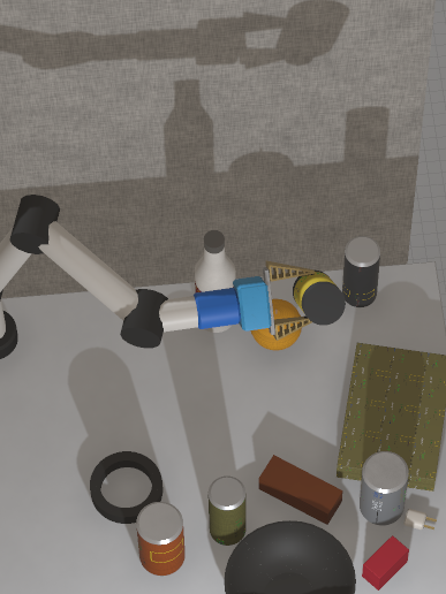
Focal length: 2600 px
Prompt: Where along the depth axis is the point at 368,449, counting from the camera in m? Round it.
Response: About 3.8 m

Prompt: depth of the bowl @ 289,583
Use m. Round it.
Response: About 3.7 m

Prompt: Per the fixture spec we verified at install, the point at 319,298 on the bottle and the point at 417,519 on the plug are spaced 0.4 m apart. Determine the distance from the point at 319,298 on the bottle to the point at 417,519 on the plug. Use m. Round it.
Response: 0.4 m

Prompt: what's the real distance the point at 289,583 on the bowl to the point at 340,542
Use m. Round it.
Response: About 0.1 m

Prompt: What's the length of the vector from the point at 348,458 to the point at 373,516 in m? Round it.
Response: About 0.1 m

